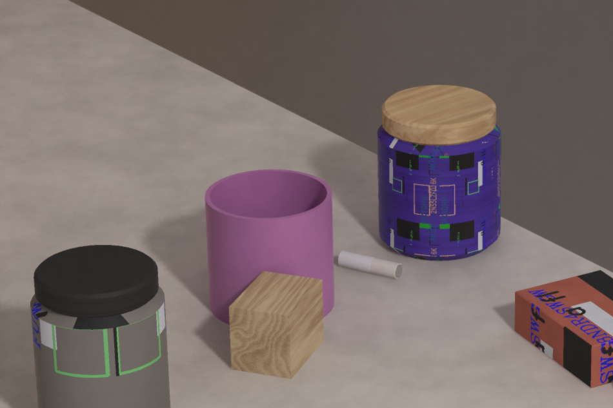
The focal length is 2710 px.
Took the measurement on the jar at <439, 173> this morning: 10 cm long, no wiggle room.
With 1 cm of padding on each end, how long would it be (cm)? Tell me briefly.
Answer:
That comes to 12 cm.
